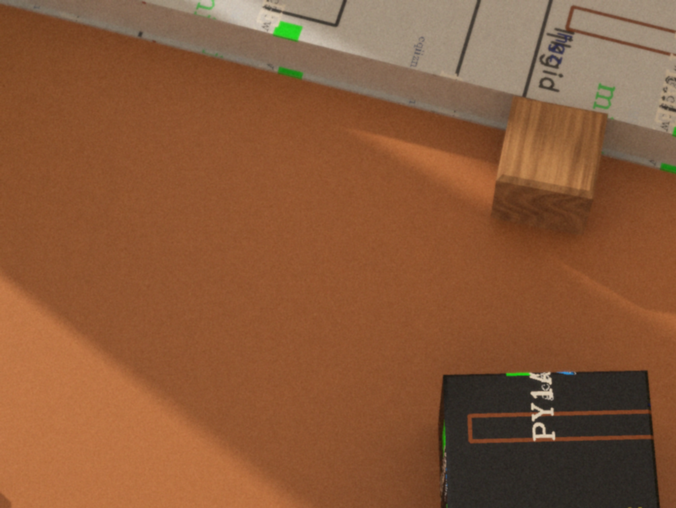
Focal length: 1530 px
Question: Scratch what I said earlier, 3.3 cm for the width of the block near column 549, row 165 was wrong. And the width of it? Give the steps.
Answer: Distance: about 35.1 cm
Edge pixels: (501, 156), (597, 174)
Size in pixels = sqrt((597 - 501)^2 + (174 - 156)^2) = 98 px
Actual size = distance * size in pixels / focal length = 35.1 * 98 / 1530 = 2.2 cm
